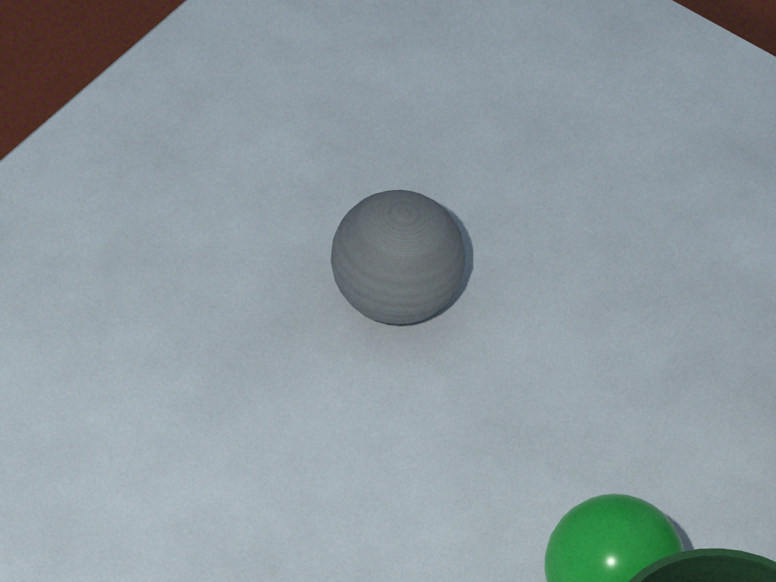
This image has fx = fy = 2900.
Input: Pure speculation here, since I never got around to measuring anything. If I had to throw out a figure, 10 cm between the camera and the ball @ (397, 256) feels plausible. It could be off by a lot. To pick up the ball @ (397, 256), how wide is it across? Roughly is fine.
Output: 5 cm
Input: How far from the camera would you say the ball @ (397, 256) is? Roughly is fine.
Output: 110 cm
